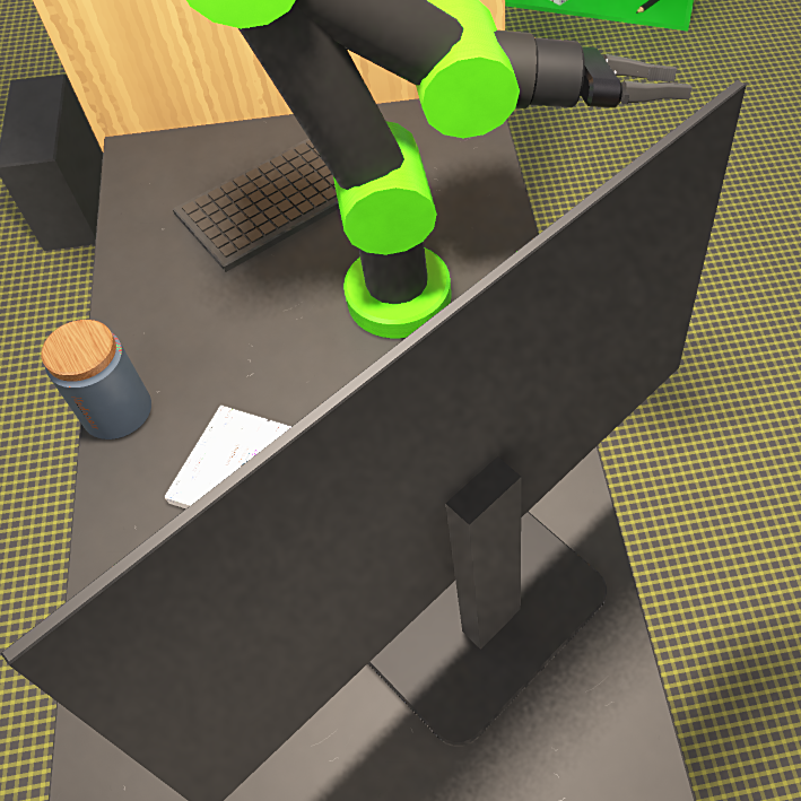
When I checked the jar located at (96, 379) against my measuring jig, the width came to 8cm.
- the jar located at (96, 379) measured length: 14cm
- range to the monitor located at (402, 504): 70cm
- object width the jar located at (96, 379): 8cm
